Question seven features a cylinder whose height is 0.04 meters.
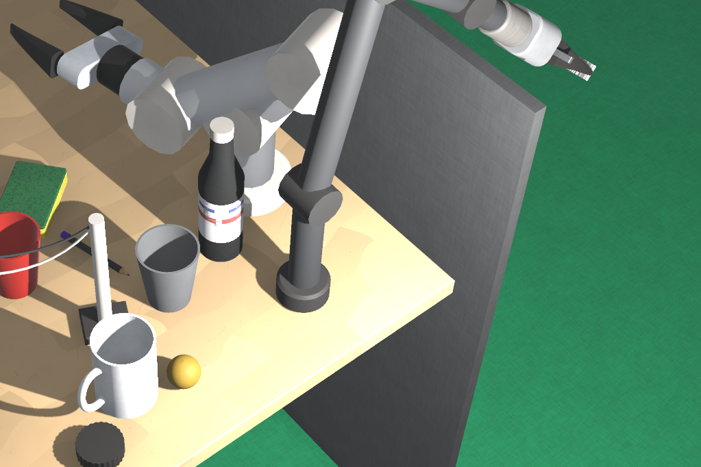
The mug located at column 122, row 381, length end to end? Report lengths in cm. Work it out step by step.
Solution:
Depth ≈ 169.2 cm
Opposite edges: (113, 416), (133, 314)
Span in the image = √((133 - 113)² + (416 - 314)²) = 104 px
Focal length ≈ 1390 px
True span = depth · span in the image / focal length = 169.2 · 104 / 1390 = 12.7 cm
